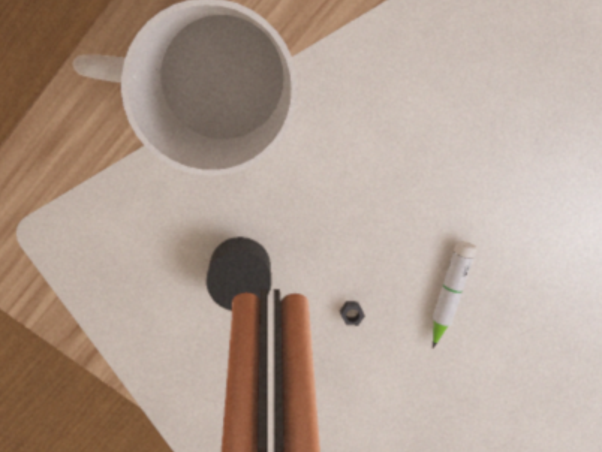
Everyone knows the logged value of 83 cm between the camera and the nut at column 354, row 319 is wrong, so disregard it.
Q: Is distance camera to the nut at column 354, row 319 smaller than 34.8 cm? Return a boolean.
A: false
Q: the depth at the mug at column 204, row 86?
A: The mug at column 204, row 86 is at a depth of 36.2 cm.
